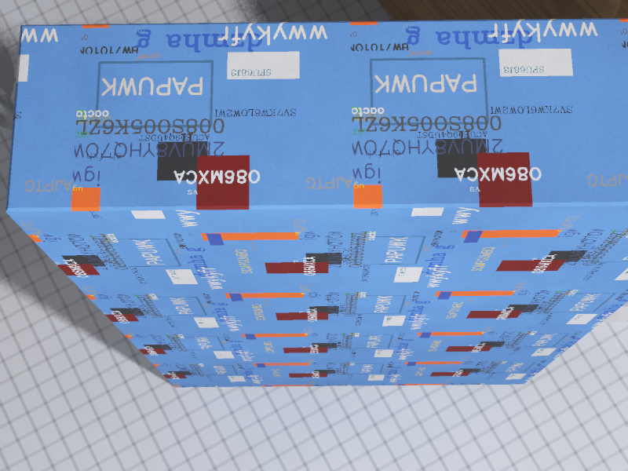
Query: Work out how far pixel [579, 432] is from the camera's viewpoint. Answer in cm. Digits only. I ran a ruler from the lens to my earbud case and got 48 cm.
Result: 55
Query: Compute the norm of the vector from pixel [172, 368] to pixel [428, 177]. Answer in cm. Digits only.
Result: 26
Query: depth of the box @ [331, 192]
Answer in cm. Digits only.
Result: 26
